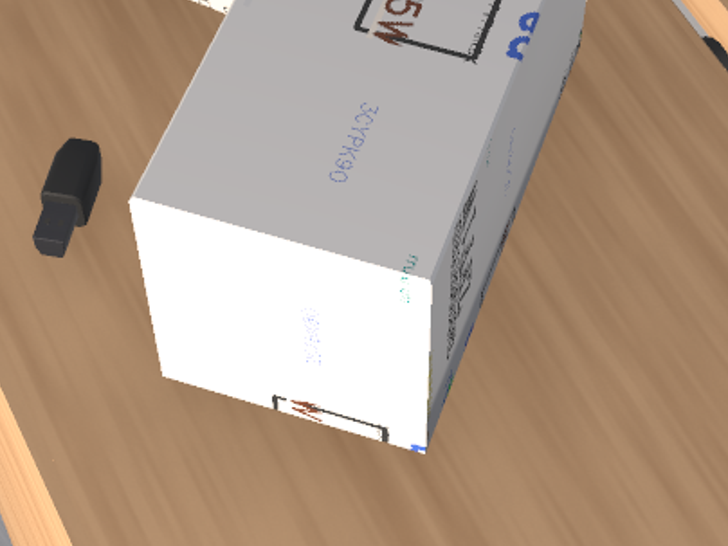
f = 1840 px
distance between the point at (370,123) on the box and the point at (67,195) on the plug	4 inches.
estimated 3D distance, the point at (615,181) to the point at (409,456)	4 inches.
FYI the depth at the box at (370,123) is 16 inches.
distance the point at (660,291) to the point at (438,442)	3 inches.
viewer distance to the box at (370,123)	16 inches.
